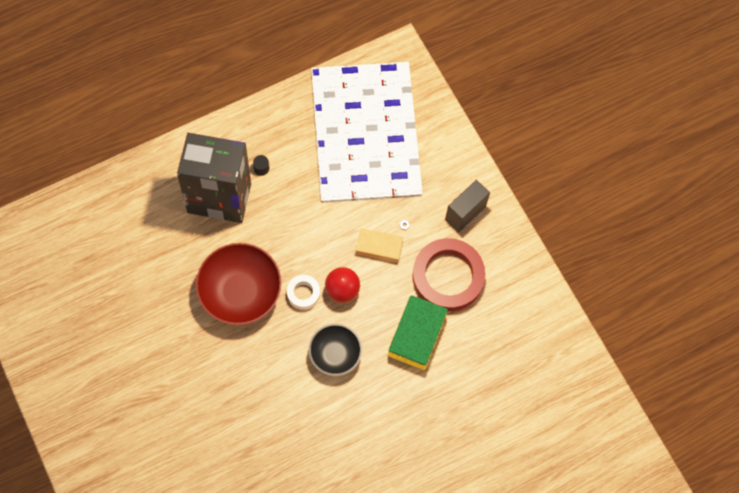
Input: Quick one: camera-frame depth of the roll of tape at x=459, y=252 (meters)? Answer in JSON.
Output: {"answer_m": 2.15}
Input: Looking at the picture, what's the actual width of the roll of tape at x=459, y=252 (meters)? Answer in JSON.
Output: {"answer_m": 0.11}
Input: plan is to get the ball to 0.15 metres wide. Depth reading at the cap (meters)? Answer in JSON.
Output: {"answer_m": 2.2}
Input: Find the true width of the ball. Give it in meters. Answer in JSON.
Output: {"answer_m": 0.05}
